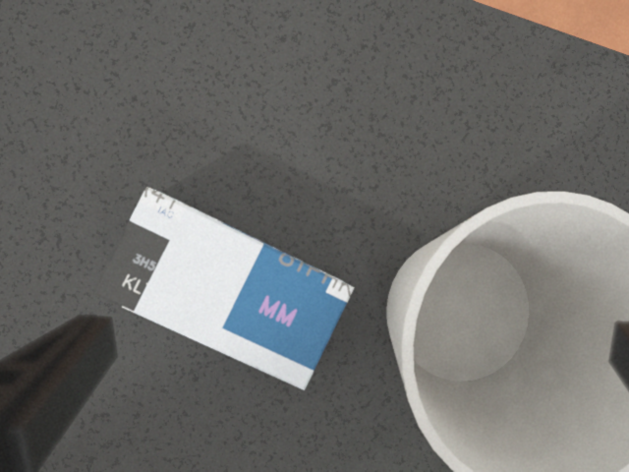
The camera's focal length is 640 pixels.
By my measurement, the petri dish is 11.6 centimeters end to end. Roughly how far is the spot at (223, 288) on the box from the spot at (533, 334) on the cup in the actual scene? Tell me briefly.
My estimate is 12 centimeters.
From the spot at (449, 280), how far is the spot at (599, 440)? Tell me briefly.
About 7.9 centimeters.
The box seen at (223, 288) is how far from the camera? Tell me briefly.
Approximately 20.6 centimeters.
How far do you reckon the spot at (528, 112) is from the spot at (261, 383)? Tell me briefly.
It's about 14.8 centimeters.
